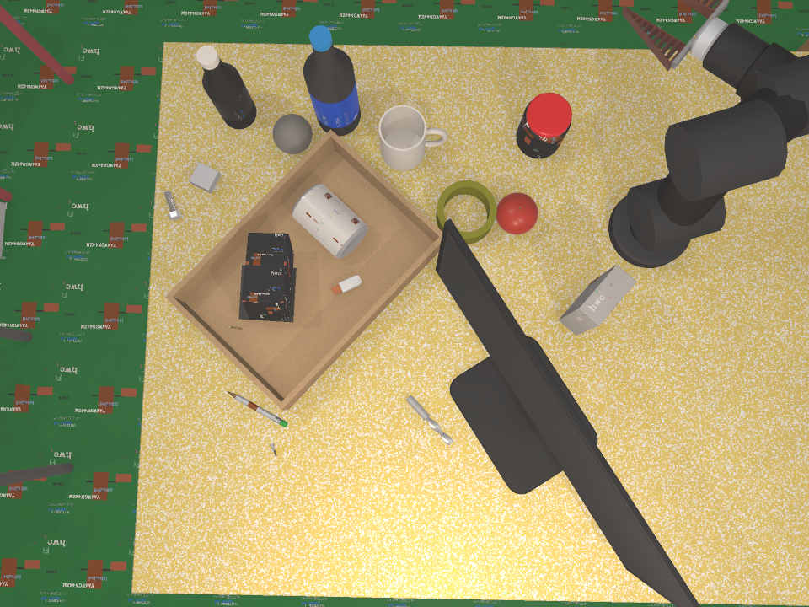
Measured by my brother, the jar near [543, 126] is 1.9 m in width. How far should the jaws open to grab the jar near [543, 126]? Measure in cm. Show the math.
1.9 m can't be right, so I'll go by the picture.
Distance from the camera ≈ 127.9 cm
Opposite edges: (524, 115), (564, 136)
Span in pixels = √((564 − 524)² + (136 − 115)²) = 45 px
Focal length ≈ 810 px
Physical span = distance from the camera × span in pixels / focal length = 127.9 × 45 / 810 = 7.1 cm
